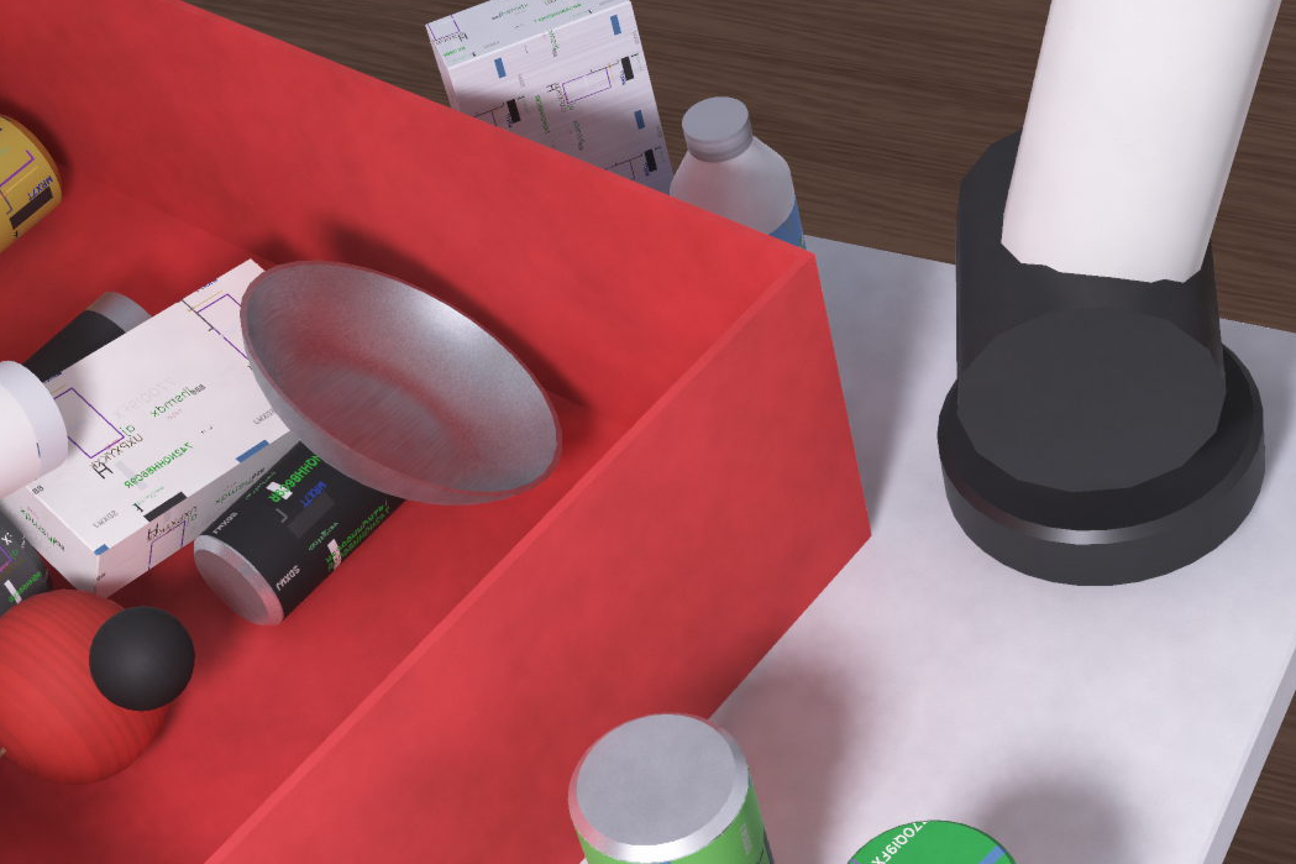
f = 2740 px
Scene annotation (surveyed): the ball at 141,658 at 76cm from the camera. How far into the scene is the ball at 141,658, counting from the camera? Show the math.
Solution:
Distance = 76.0 cm, as given
So the depth is 76.0 cm.
